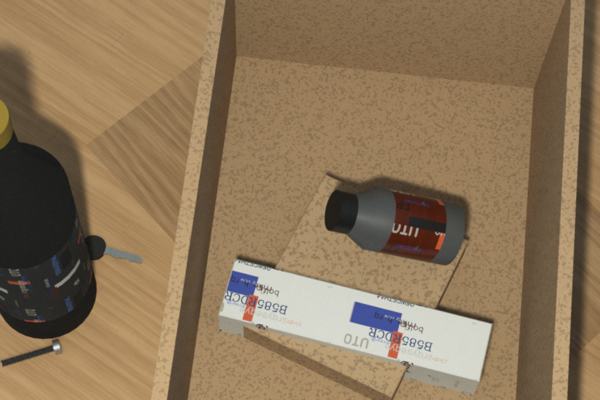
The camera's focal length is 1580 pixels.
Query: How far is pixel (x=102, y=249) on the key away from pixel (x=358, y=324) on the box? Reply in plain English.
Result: A string stretched from pixel (x=102, y=249) on the key to pixel (x=358, y=324) on the box would measure 208 mm.
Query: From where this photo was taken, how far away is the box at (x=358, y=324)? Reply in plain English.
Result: The camera is separated from the box at (x=358, y=324) by 1147 mm.
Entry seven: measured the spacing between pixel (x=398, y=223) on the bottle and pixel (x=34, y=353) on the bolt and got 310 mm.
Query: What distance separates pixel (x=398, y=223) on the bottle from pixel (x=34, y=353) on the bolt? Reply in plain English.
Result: The Euclidean distance from pixel (x=398, y=223) on the bottle to pixel (x=34, y=353) on the bolt measures 310 mm.
